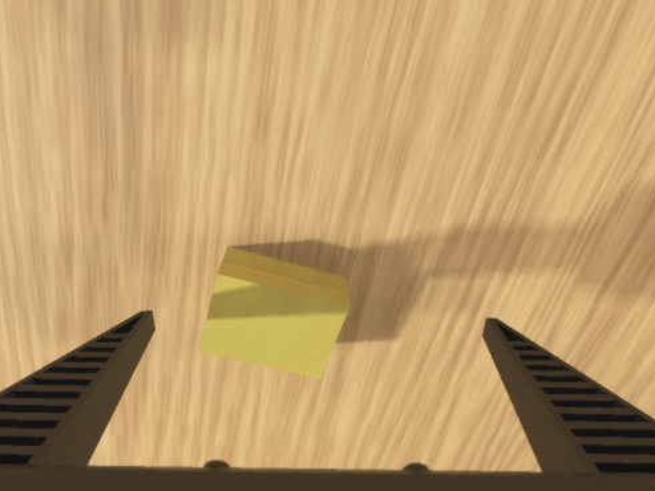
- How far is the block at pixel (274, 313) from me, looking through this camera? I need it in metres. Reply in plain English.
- Its depth is about 0.15 meters.
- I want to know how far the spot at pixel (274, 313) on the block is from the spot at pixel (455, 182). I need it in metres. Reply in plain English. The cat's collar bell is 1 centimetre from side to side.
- Looks like 0.075 meters.
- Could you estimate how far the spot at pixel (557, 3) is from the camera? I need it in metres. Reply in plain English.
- 0.127 meters from the camera.
